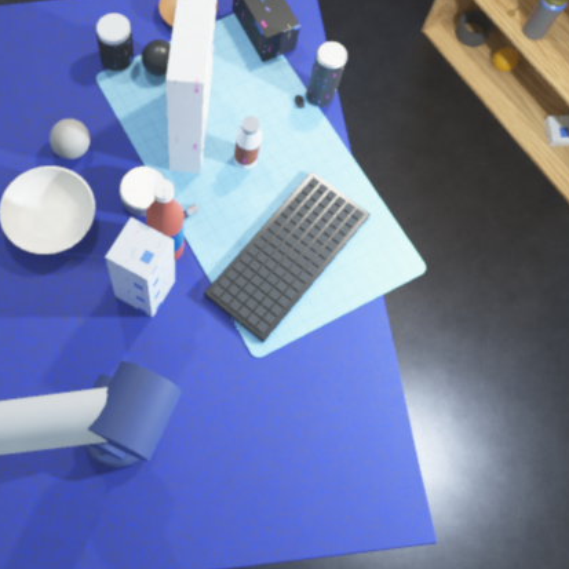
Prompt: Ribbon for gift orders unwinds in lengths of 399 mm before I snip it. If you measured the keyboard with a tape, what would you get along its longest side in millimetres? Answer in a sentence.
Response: Along its longest axis, the keyboard measures 299 mm.

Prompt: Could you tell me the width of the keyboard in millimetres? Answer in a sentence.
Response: Width-wise, the keyboard comes in at 127 mm.

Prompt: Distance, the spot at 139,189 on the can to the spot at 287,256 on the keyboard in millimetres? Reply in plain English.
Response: Straight-line distance, the spot at 139,189 on the can to the spot at 287,256 on the keyboard: 280 mm.

